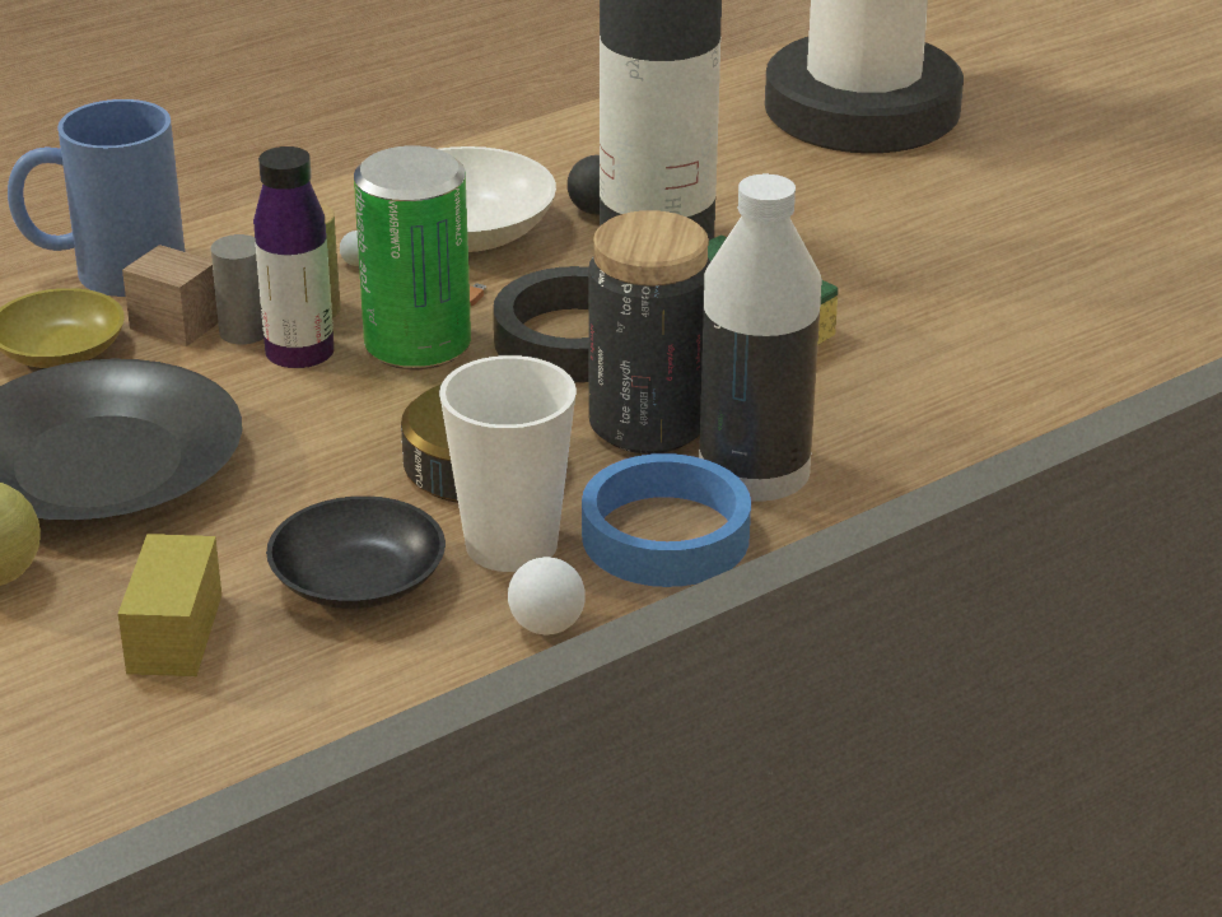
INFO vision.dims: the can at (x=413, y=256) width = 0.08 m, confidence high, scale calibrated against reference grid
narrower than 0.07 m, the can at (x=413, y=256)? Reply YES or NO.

NO

